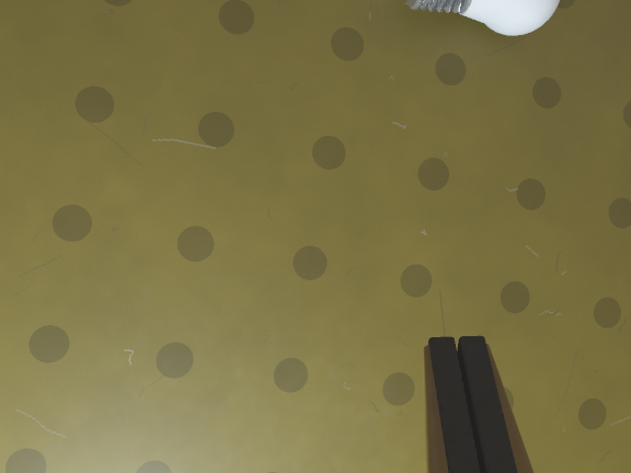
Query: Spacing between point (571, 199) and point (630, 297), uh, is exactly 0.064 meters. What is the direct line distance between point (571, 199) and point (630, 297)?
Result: 0.064 meters
